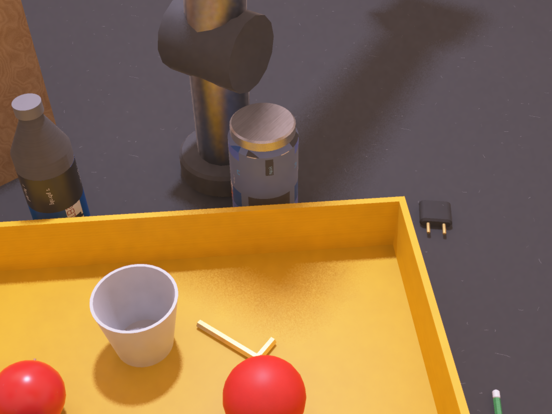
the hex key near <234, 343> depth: 76 cm
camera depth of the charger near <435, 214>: 89 cm
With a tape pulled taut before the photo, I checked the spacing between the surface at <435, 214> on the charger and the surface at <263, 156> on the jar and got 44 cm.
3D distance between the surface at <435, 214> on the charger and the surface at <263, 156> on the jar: 44 cm
